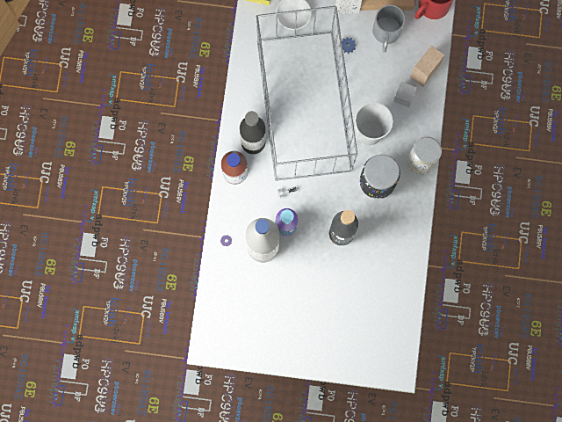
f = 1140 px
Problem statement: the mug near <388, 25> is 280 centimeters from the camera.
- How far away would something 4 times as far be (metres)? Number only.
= 11.2
